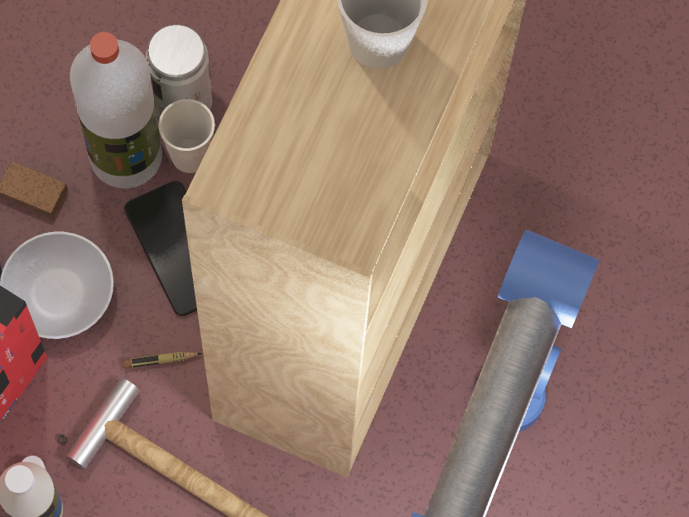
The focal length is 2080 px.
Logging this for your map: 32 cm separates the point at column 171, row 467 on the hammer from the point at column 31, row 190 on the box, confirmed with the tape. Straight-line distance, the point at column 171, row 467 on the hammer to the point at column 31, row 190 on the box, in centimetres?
The vector from the point at column 171, row 467 on the hammer to the point at column 31, row 190 on the box has a length of 32 cm.
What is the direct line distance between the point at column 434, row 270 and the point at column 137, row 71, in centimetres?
Measured point to point, the point at column 434, row 270 and the point at column 137, row 71 are 37 cm apart.
